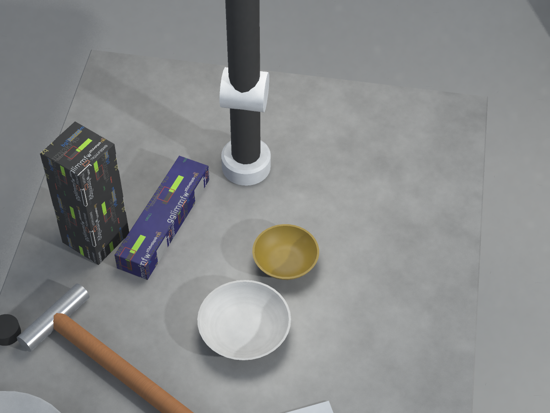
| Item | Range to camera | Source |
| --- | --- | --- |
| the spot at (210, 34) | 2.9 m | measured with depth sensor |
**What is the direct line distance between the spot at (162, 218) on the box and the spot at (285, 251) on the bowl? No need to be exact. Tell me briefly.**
I get 0.2 m.

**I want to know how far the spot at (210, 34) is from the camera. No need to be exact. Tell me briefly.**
Using the given value, 2.9 m.

